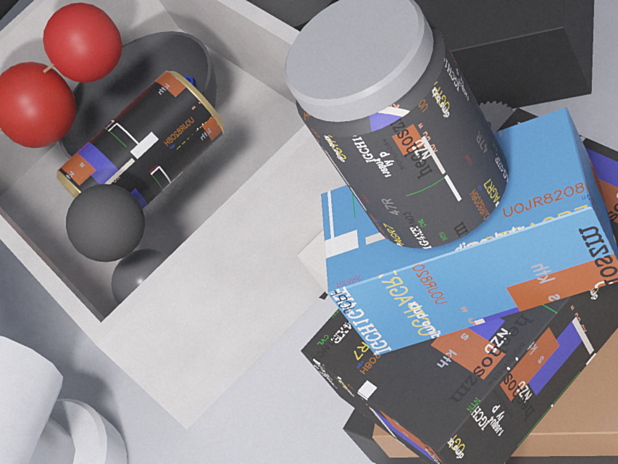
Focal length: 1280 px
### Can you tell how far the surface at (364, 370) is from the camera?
69.3 cm

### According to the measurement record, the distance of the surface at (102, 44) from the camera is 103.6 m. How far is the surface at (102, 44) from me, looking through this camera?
Roughly 103.6 cm. The 103.6 m figure must have the wrong number or unit.

